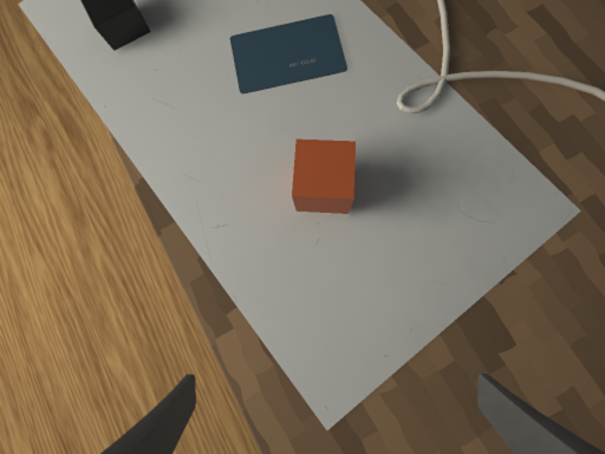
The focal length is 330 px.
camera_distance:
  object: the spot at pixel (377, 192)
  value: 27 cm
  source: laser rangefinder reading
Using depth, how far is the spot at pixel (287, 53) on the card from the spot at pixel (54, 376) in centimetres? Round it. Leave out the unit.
127

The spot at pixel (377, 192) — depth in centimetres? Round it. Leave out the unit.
27

